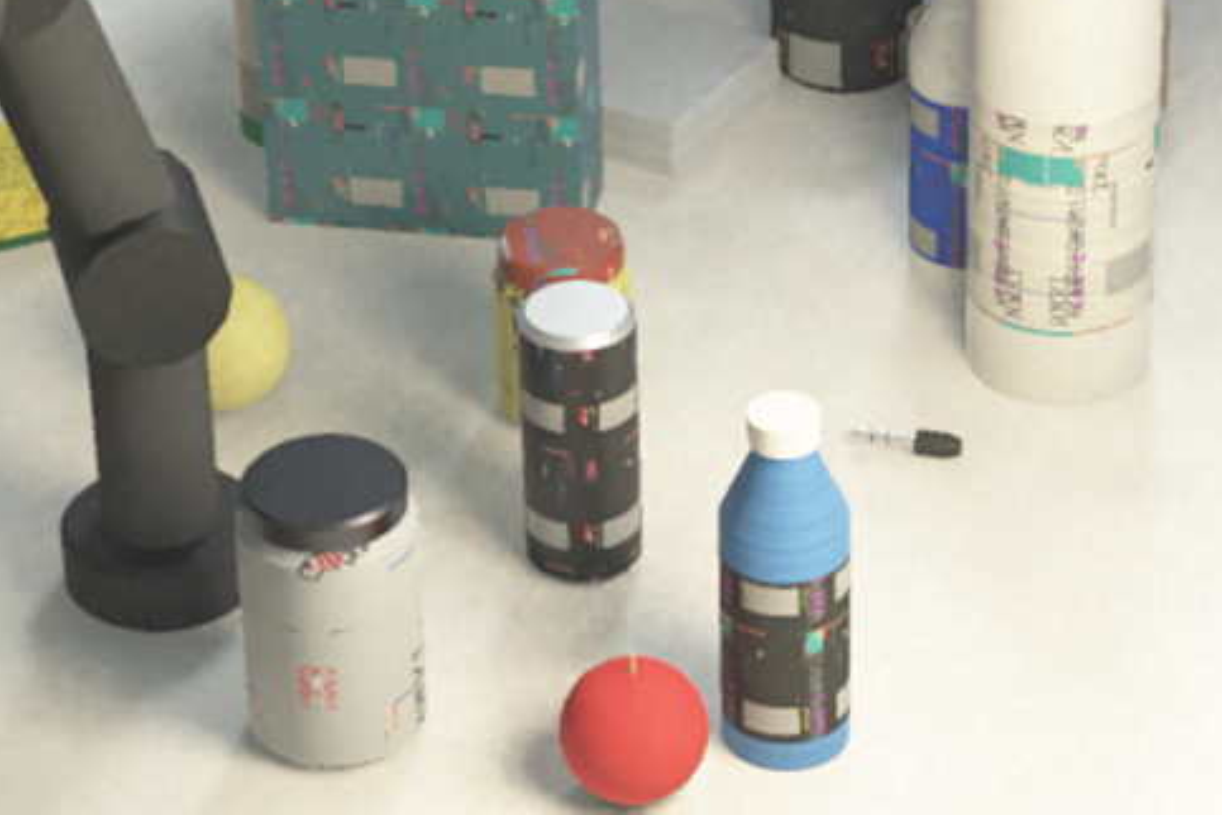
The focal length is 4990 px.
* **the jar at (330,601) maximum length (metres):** 0.14
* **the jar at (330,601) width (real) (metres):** 0.08
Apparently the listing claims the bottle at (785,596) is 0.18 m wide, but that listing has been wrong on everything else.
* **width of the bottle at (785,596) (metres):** 0.05
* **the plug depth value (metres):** 2.32
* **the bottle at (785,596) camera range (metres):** 2.08
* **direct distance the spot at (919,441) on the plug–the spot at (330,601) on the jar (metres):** 0.36
